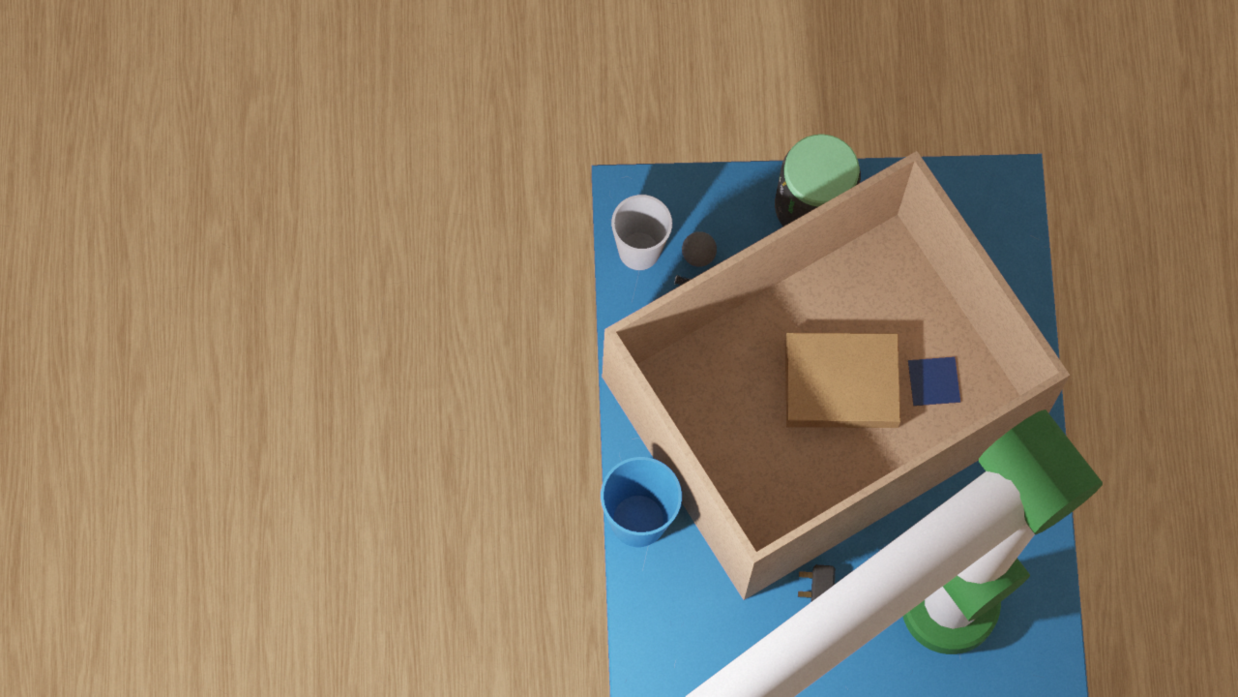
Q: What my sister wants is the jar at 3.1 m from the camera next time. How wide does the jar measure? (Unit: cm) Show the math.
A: Depth ≈ 330.9 cm
Endpoints: (777, 192), (852, 149)
Apparent size = √((852 - 777)² + (192 - 149)²) = 86 px
Focal length ≈ 2970 px
Physical size = depth · apparent size / focal length = 330.9 · 86 / 2970 = 9.6 cm
